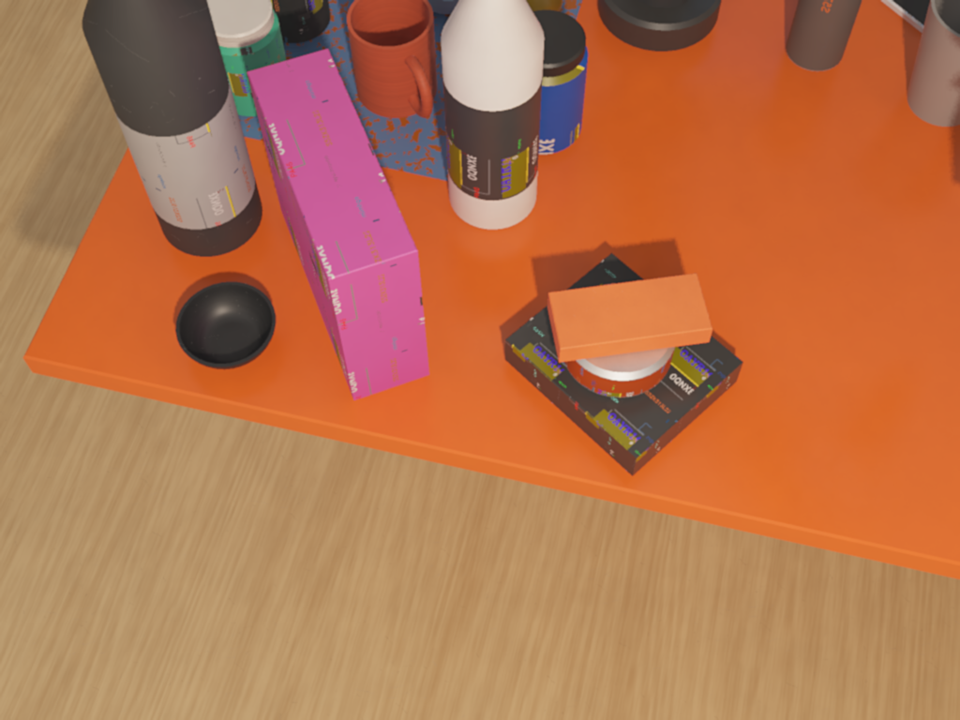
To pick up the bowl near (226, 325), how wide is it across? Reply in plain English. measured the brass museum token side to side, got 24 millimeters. Around 77 millimeters, I'd say.
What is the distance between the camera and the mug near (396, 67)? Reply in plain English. 1057 millimeters, roughly.
